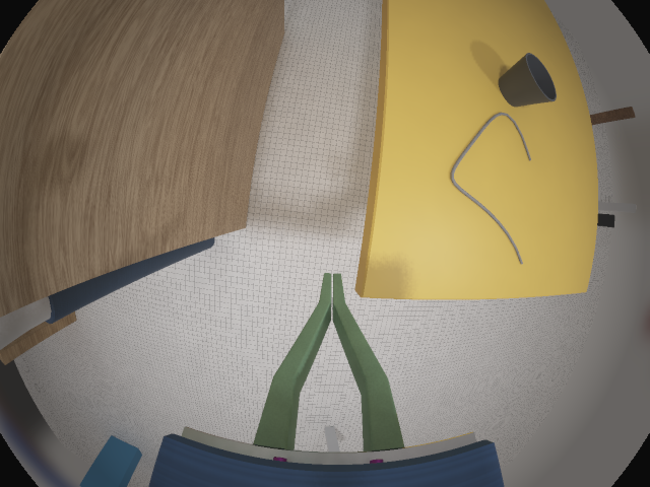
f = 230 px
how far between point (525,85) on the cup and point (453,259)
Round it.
28 cm
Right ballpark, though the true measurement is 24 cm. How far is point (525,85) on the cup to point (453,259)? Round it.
24 cm
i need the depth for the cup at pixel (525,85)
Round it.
16 cm
